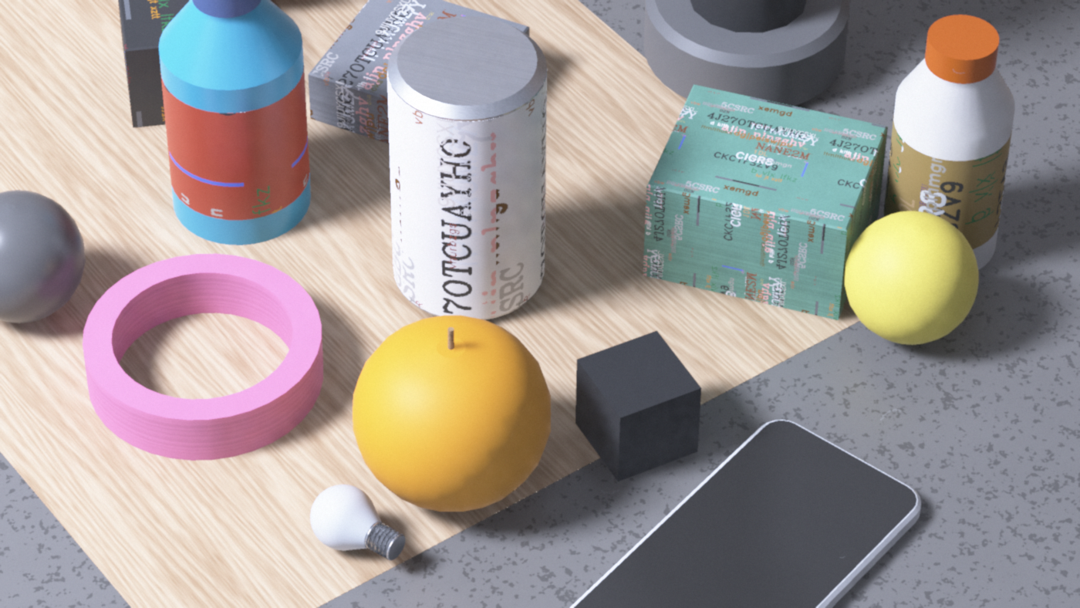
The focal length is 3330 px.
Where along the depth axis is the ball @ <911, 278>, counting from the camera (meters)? About 1.39 metres.
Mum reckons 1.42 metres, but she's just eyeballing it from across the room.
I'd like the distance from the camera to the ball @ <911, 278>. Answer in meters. About 1.39 metres.
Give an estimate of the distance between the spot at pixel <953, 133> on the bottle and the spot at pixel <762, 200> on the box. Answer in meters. About 0.09 metres.
